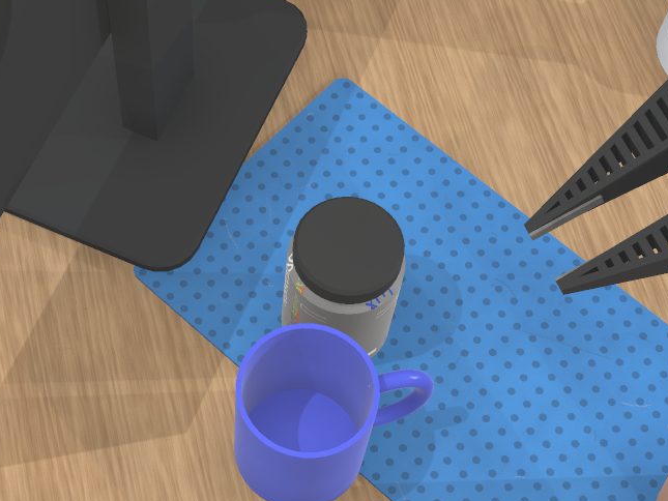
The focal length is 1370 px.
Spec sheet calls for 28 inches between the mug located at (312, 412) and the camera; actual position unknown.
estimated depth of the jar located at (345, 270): 29 inches
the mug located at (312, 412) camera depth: 31.7 inches
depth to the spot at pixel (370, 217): 29.6 inches
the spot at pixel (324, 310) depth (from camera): 29.4 inches
